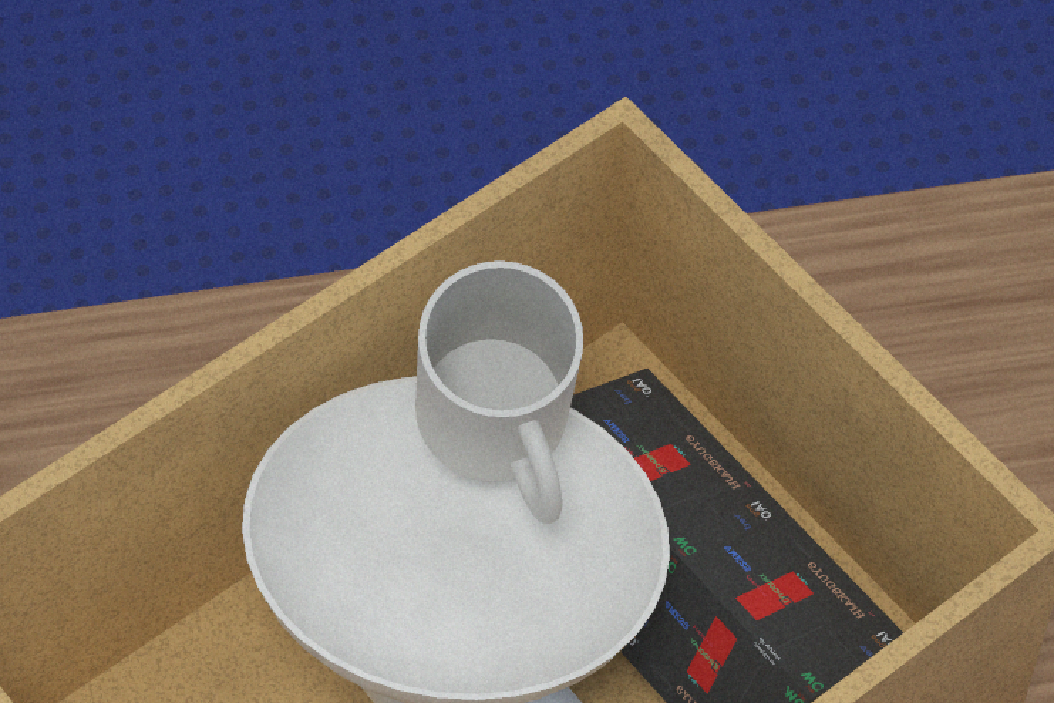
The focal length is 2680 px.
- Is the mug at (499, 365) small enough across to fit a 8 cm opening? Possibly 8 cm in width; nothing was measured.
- yes
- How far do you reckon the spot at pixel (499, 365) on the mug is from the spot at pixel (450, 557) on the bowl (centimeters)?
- My estimate is 9 cm.
